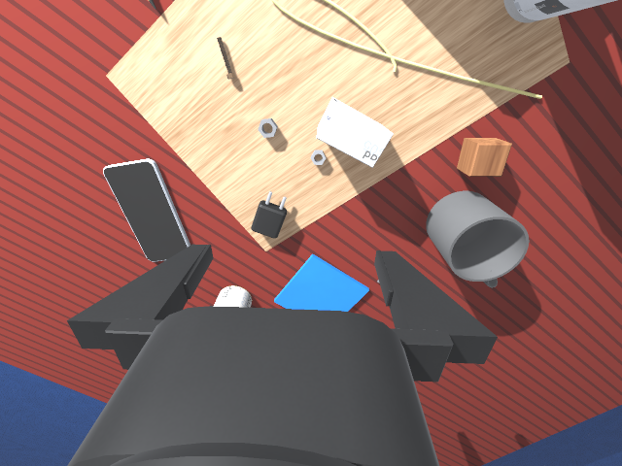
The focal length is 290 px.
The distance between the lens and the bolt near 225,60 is 30.4 cm.
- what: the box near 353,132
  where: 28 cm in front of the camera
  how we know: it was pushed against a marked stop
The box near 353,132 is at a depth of 28 cm.
